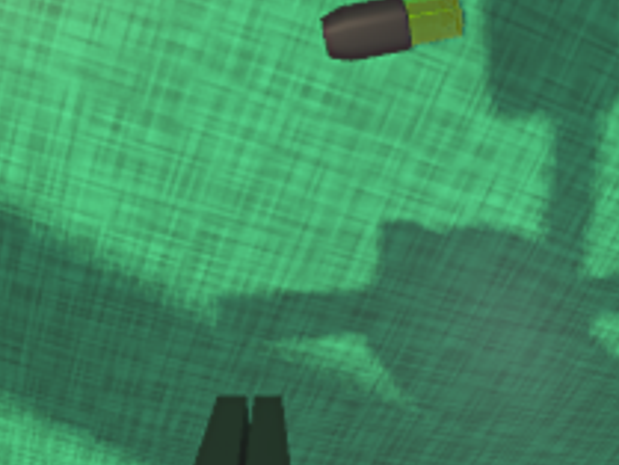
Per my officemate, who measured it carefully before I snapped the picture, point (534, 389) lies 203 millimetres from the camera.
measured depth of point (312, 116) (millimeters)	157
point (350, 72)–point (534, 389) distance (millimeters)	108
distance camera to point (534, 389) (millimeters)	203
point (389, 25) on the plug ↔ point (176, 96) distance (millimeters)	47
